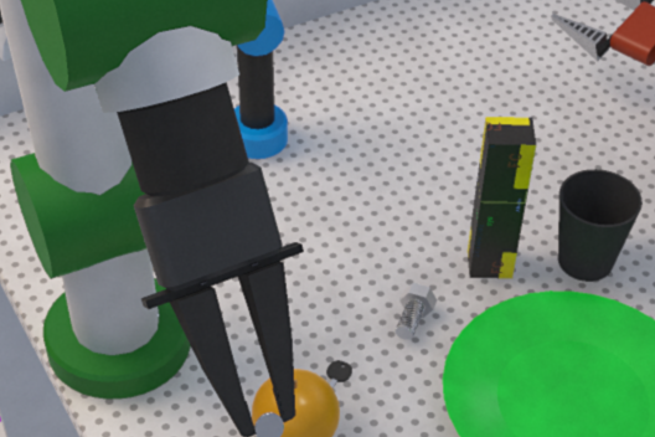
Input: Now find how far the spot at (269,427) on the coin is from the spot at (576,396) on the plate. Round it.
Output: Approximately 20 in
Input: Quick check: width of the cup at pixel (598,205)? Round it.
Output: Approximately 3 in
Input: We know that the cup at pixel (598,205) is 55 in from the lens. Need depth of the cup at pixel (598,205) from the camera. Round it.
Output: 55 in
